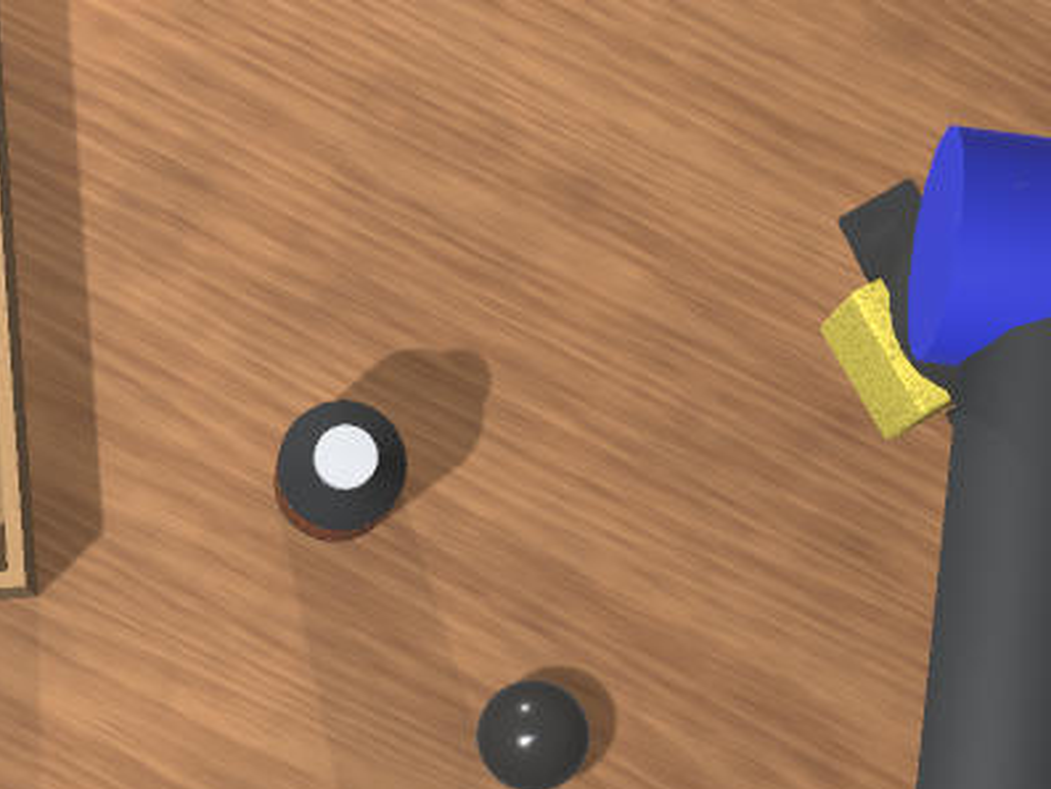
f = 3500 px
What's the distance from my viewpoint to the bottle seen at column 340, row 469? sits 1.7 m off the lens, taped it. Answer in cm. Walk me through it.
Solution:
Distance ≈ 170.0 cm (your figure)
No estimate is needed, so the answer is 170.0 cm.
